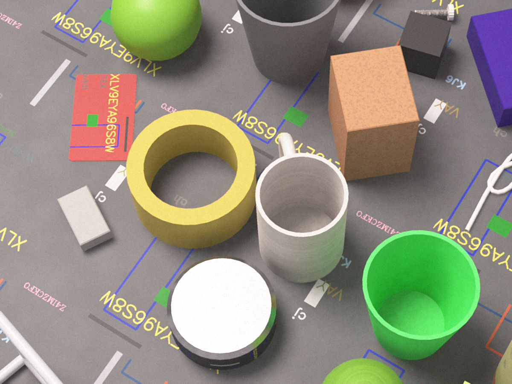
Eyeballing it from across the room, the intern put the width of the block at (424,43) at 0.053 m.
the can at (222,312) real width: 0.084 m
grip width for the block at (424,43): 0.039 m
